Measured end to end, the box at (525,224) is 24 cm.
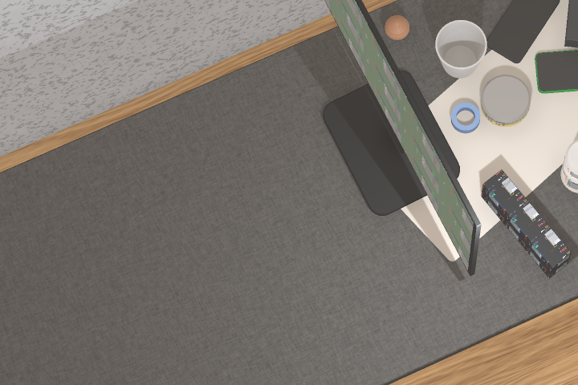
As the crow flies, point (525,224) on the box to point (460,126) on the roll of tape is 29 cm.
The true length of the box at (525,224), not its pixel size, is 24 cm.
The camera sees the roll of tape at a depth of 491 cm.
